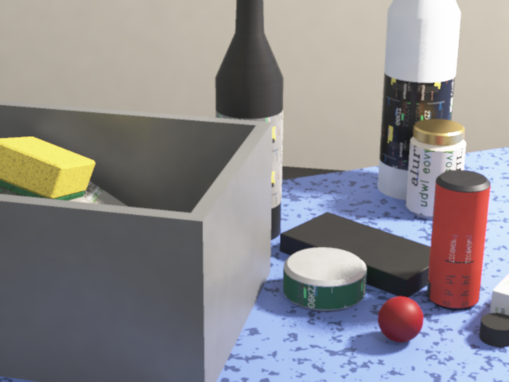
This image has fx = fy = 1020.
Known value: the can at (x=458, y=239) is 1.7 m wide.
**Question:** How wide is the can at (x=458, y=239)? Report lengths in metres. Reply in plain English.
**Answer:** That 1.7 m doesn't fit this picture. I'd estimate 0.052 m.

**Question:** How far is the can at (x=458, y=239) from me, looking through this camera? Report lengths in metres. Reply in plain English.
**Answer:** It's about 0.993 m away.

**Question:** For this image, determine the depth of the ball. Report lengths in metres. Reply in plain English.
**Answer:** 0.943 m.

